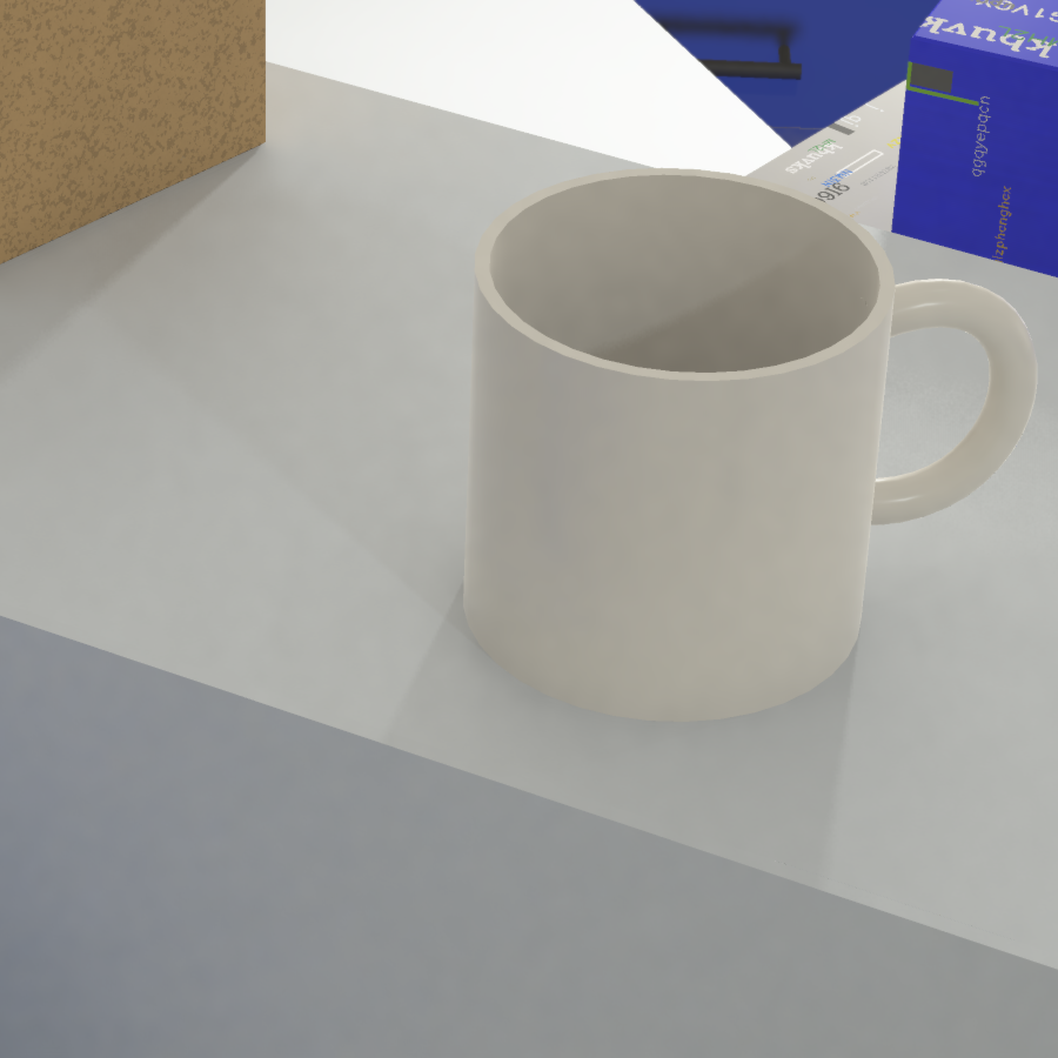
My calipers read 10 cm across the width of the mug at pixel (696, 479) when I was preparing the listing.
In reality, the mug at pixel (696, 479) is 10 cm wide.
